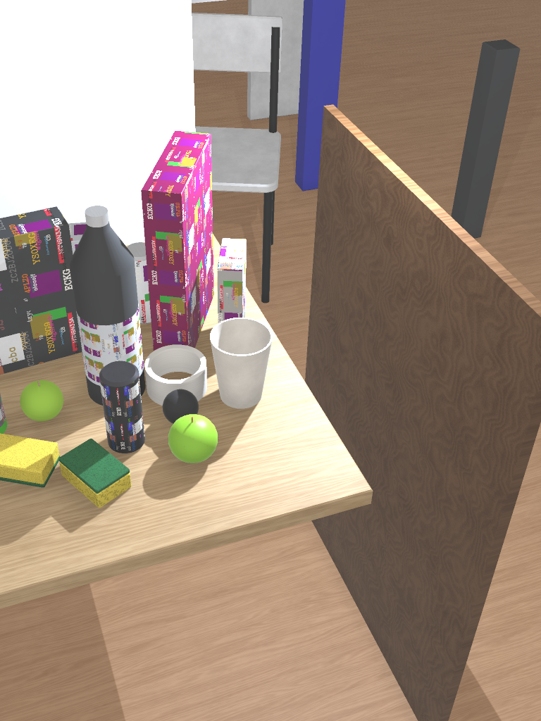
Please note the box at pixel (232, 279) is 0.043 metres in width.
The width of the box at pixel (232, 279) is 0.043 metres.
